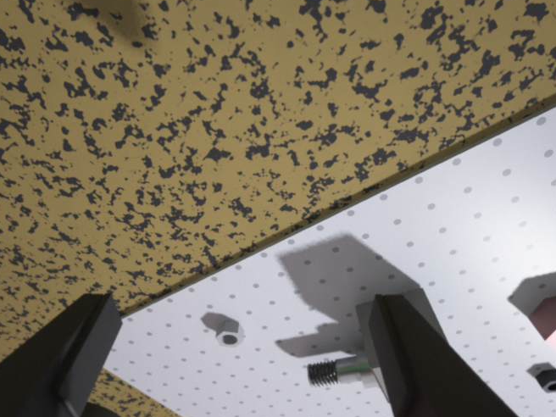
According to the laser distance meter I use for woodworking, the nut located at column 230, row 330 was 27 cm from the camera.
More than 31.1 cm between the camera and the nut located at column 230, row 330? Nope.
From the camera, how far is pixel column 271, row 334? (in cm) The depth is 28.7 cm.
